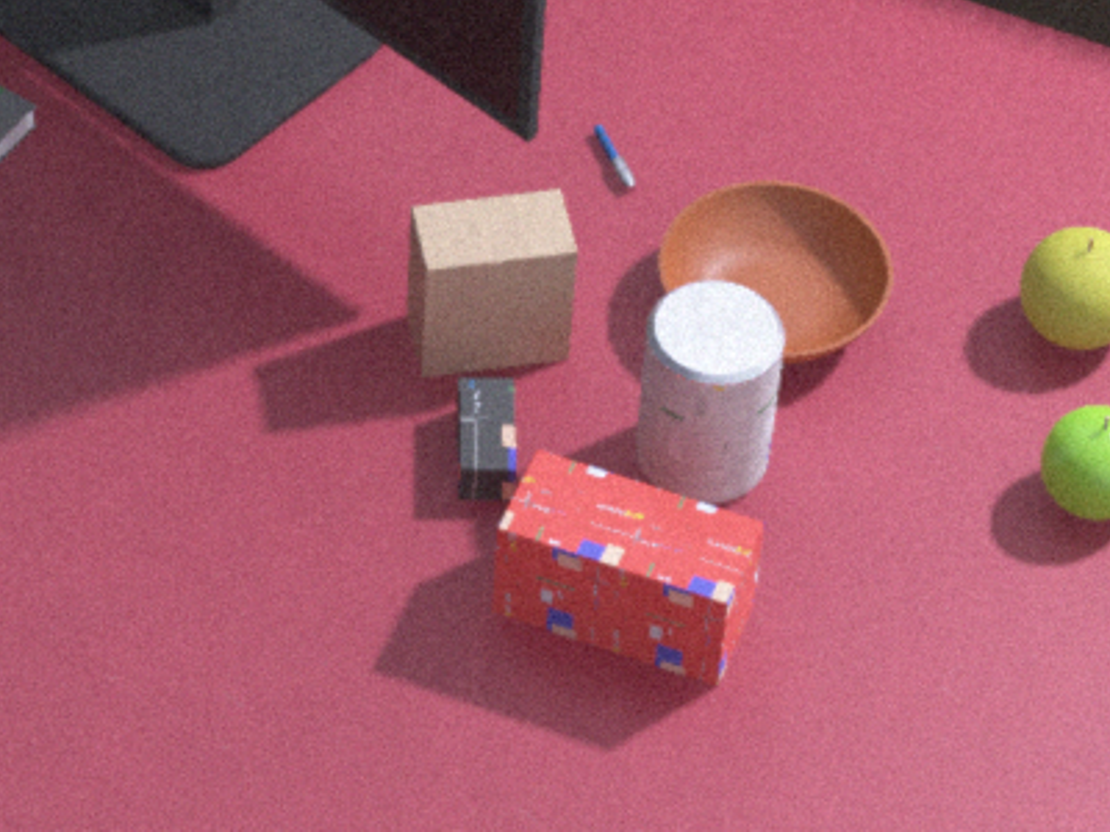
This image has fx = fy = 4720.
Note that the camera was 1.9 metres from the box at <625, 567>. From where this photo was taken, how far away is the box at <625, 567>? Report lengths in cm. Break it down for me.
Depth ≈ 190.0 cm (your figure)
There's nothing to calculate: the depth is 190.0 cm.
